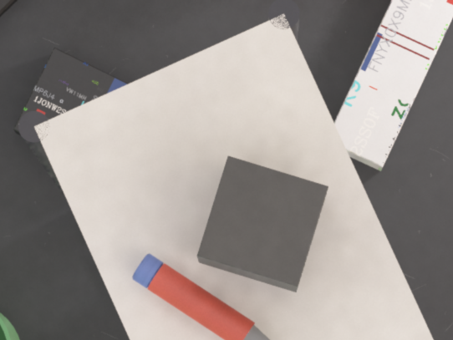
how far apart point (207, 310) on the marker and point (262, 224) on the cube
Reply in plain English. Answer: 0.07 metres
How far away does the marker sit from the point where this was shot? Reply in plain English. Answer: It's roughly 1.74 metres from the lens.
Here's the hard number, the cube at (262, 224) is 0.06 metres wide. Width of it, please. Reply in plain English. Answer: 0.06 metres wide.
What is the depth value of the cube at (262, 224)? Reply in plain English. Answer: The depth is 1.73 metres.
